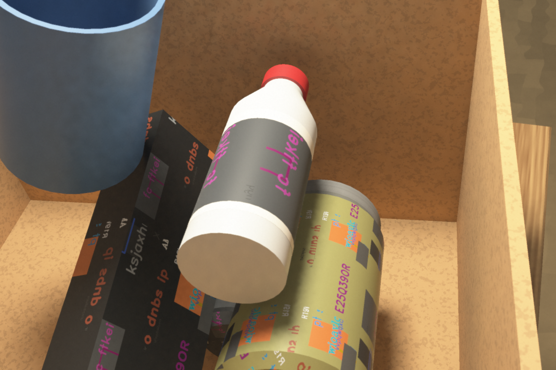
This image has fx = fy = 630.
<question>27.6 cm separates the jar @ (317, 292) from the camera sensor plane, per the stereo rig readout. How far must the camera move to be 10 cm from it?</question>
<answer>That comes to 17.6 cm.</answer>
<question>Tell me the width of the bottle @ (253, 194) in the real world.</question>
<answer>4.3 cm</answer>
